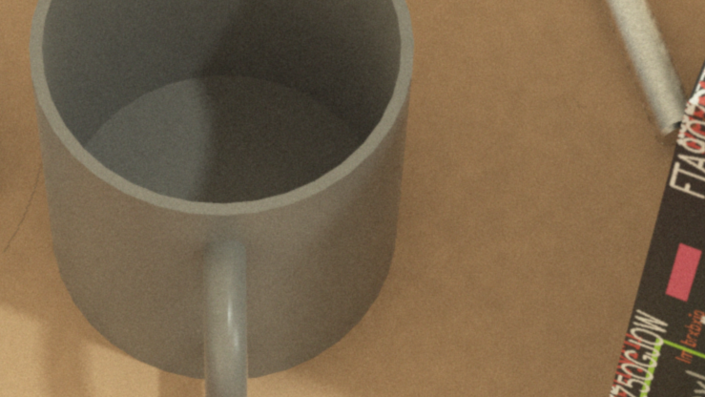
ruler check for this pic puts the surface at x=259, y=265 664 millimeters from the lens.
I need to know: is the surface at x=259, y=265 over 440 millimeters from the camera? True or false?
true
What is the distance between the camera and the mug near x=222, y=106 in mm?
The depth is 747 millimeters.
